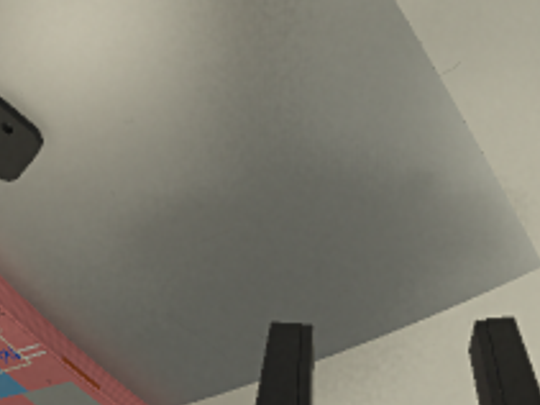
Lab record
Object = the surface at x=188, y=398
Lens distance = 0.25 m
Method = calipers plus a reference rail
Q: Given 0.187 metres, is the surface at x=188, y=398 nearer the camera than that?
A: No
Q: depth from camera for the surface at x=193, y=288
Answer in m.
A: 0.205 metres
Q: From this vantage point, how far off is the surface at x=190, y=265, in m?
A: 0.198 metres
